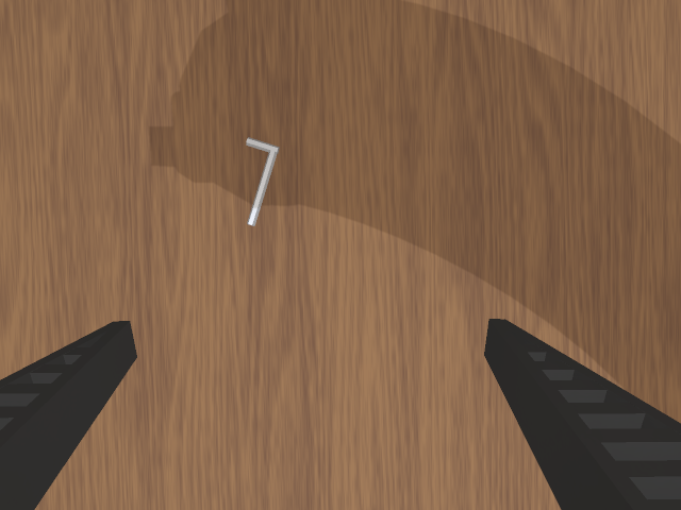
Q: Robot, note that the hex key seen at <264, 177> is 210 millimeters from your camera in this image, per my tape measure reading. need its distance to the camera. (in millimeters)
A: 210 millimeters
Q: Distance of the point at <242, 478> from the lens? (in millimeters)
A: Roughly 217 millimeters
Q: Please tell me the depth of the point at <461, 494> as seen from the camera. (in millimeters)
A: Roughly 219 millimeters
